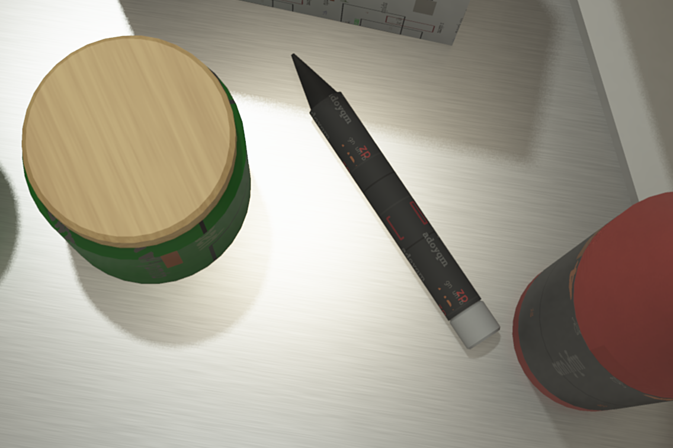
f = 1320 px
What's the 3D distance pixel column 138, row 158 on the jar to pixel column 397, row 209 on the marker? About 12.7 centimetres, straight-line.
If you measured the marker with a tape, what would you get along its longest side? I'd say 14.6 centimetres.
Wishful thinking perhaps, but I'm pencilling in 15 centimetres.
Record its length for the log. I make the marker about 14.6 centimetres.
